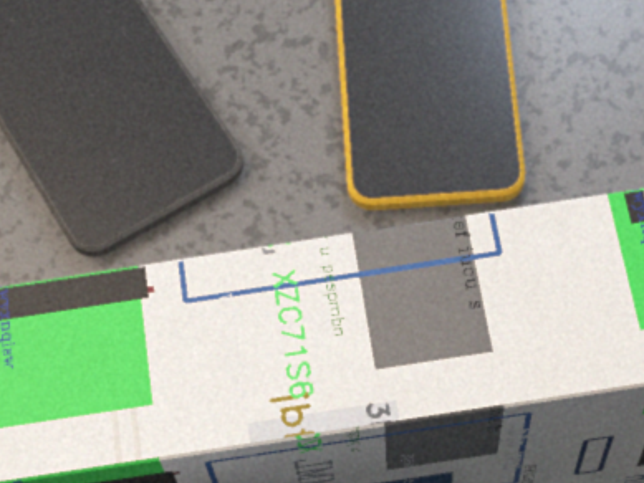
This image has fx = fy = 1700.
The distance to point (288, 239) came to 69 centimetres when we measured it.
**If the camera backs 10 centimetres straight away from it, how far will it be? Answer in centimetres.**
79 centimetres

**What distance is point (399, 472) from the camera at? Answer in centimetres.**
50.8 centimetres

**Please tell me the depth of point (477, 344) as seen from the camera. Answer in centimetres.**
47.6 centimetres

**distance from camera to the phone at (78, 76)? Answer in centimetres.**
71.7 centimetres

